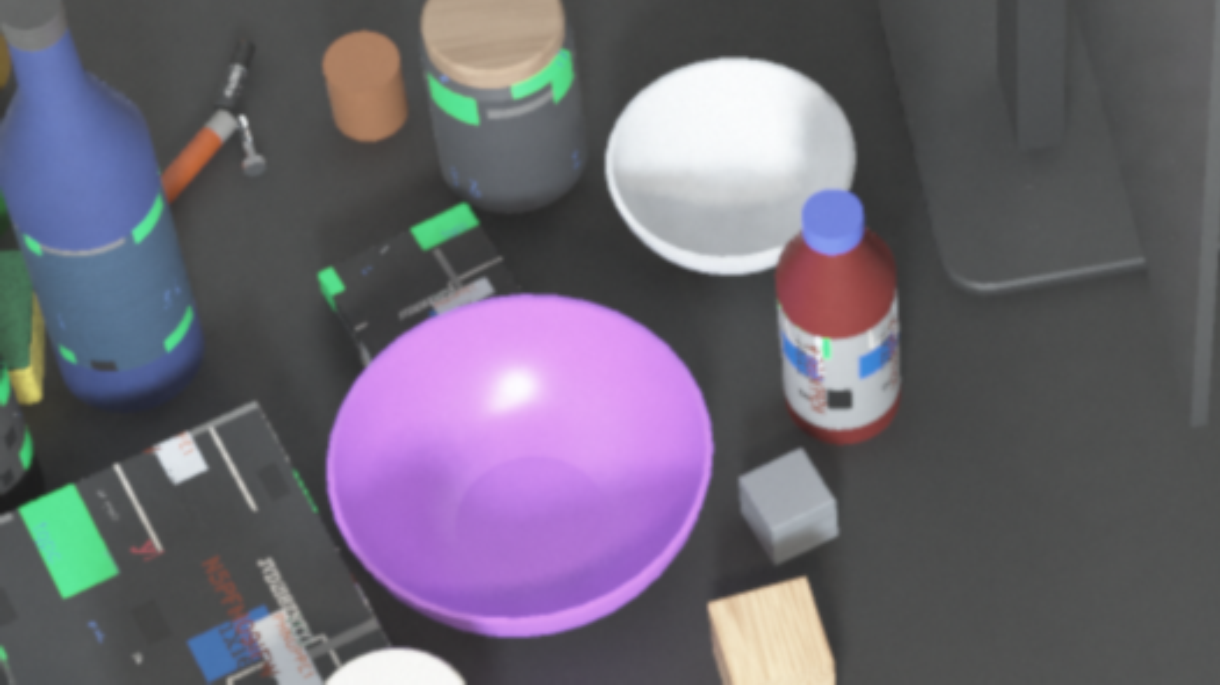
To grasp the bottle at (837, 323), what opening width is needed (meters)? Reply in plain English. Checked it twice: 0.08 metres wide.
Based on your figure, 0.08 metres.
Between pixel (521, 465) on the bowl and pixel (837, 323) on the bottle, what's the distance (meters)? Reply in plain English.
Straight line: 0.28 metres.
